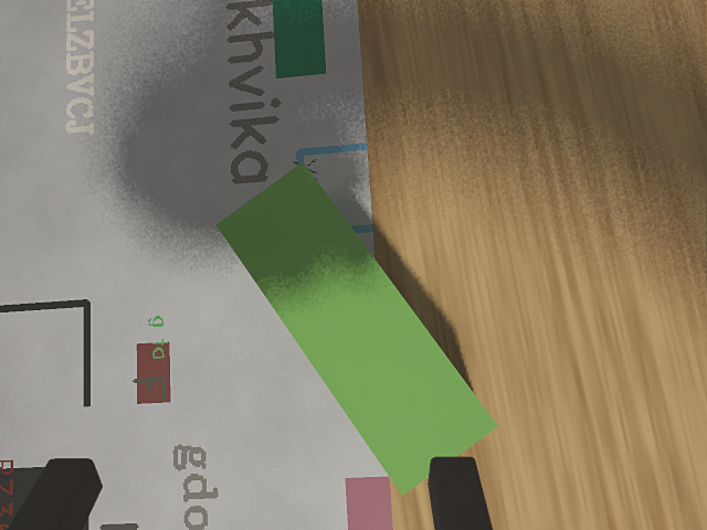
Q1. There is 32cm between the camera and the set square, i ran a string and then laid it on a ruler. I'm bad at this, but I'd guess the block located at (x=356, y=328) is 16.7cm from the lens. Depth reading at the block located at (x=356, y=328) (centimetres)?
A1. About 19.9cm.

